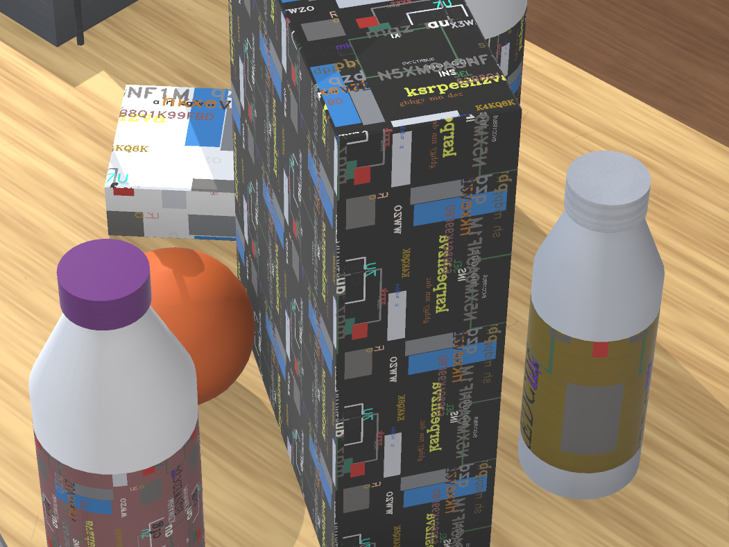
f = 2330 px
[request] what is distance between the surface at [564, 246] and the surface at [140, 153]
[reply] The Euclidean distance from the surface at [564, 246] to the surface at [140, 153] measures 9.7 inches.
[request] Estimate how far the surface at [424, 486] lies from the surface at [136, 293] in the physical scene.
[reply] The 3D distance between the surface at [136, 293] and the surface at [424, 486] comes to 6 inches.
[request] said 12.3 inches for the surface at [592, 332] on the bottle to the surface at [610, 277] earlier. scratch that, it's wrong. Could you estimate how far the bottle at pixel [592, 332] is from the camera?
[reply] The depth of the bottle at pixel [592, 332] is 33.3 inches.
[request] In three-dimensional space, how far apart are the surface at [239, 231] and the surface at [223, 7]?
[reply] The distance from the surface at [239, 231] to the surface at [223, 7] is 9 inches.
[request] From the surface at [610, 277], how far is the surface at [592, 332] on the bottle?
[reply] From the surface at [592, 332] on the bottle to the surface at [610, 277] it is 0.9 inches.
